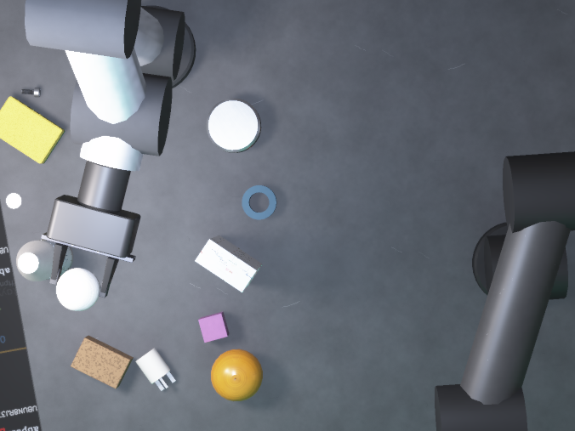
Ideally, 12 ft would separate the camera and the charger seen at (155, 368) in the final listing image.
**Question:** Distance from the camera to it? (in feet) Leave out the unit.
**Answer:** 6.8

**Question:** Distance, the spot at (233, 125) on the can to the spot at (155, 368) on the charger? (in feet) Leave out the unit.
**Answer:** 1.3

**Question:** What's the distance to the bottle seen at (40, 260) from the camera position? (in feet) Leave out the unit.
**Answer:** 6.4

